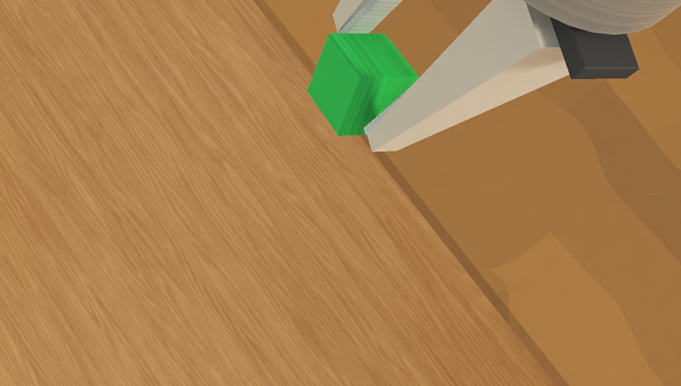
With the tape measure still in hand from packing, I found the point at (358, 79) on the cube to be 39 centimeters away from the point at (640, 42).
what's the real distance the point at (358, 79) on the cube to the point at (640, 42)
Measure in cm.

39 cm

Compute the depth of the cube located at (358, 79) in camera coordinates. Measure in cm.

The depth is 46.6 cm.

